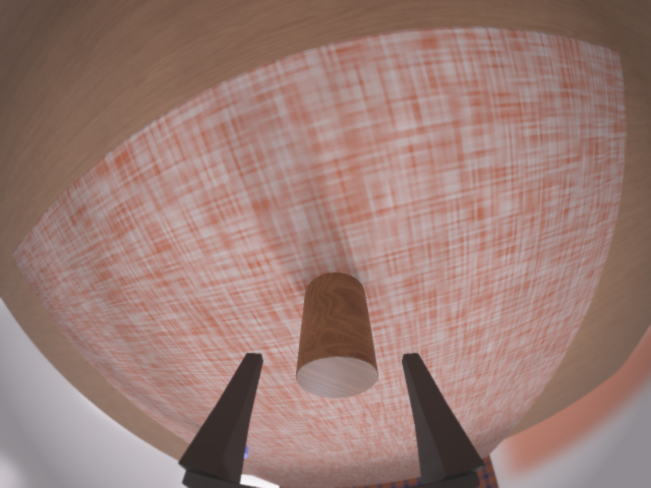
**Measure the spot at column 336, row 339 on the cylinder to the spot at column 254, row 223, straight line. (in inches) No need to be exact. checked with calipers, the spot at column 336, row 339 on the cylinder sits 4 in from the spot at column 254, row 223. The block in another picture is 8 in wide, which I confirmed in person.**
4

